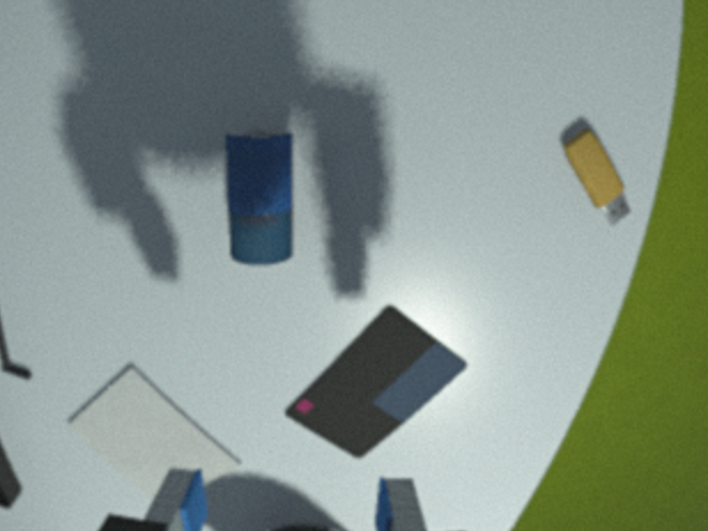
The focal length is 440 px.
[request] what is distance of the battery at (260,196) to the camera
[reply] around 15.8 centimeters
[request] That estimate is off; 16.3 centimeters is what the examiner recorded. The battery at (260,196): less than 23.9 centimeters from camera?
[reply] yes
